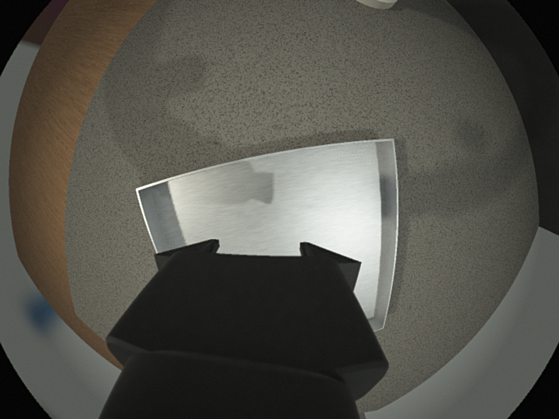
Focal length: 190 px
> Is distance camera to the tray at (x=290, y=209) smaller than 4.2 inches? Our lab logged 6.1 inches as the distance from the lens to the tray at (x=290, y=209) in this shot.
No
